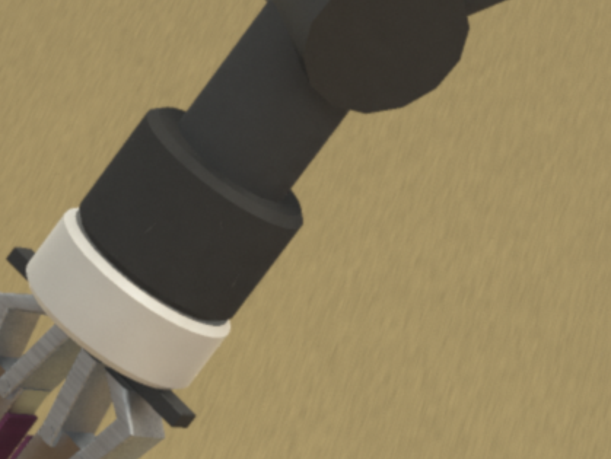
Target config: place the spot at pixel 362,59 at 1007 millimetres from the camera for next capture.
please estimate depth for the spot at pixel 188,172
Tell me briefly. About 1163 millimetres.
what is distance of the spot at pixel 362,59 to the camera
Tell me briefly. Somewhere near 1153 millimetres.
